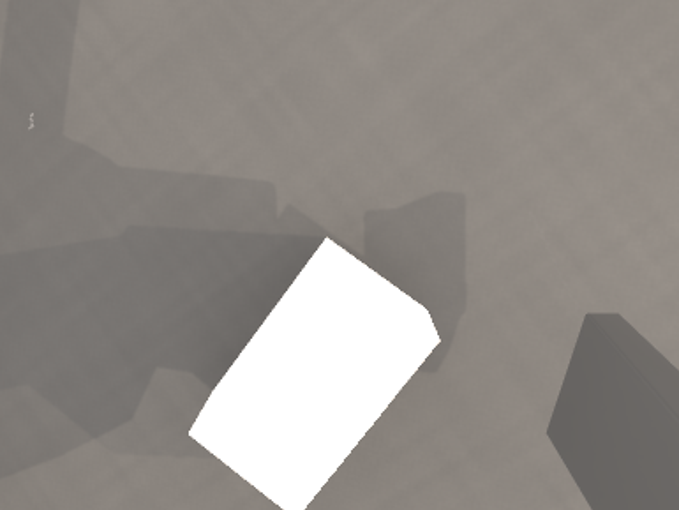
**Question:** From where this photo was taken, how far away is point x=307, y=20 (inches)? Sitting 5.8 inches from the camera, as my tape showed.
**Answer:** 5.8

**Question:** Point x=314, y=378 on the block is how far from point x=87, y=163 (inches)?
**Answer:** 3.2

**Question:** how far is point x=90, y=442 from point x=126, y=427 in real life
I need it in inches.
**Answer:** 0.5

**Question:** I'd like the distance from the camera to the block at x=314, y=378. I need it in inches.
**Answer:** 5.4

